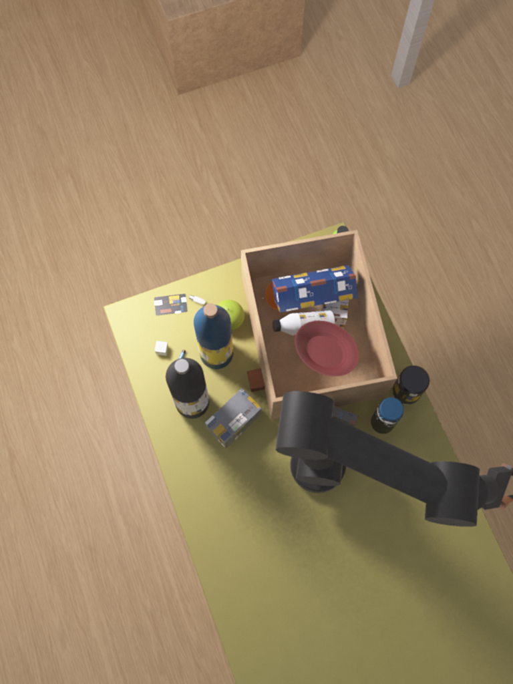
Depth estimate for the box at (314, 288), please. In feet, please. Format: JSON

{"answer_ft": 6.2}

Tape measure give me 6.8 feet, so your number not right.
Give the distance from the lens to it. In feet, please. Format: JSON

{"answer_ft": 6.8}

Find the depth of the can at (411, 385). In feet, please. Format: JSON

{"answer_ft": 6.7}

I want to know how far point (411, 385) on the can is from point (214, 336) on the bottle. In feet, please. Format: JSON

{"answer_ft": 1.8}

